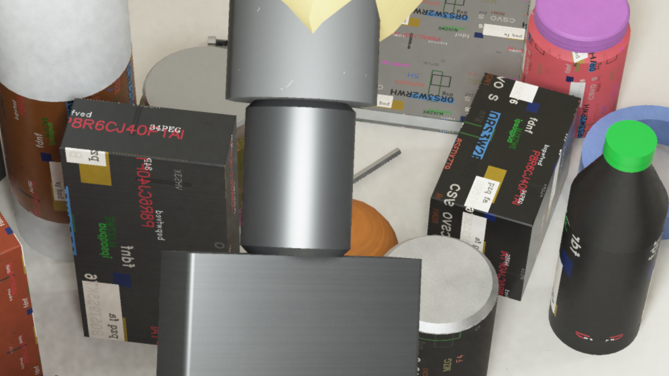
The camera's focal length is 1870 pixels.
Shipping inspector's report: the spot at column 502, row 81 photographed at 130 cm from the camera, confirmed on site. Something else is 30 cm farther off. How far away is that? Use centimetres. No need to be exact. 160 cm.
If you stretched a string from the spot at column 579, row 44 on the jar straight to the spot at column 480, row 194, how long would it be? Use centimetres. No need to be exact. About 14 cm.
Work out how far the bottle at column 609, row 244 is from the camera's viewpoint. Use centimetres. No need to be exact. About 116 cm.
